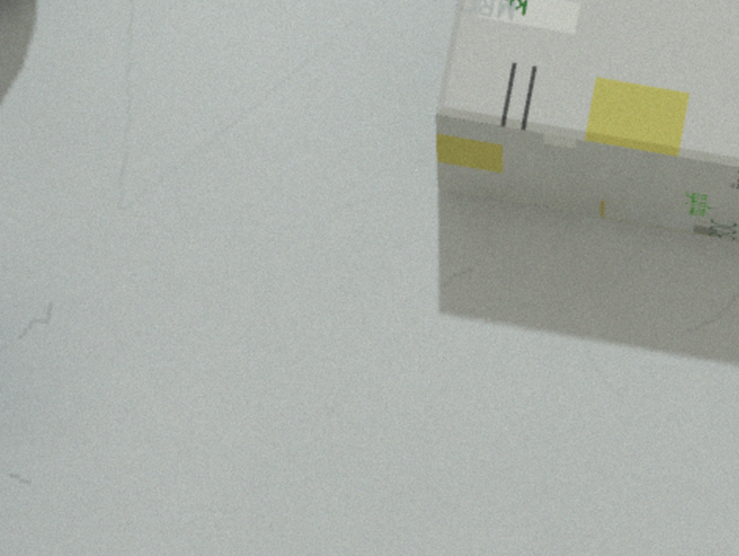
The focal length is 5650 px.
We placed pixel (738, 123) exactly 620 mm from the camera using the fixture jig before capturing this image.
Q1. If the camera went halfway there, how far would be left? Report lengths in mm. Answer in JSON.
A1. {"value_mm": 310}

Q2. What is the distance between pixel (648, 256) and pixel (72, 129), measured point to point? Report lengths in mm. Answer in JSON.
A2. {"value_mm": 68}

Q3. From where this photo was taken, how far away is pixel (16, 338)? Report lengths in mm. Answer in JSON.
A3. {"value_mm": 645}

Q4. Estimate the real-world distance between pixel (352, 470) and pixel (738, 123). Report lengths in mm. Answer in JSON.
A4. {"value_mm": 61}

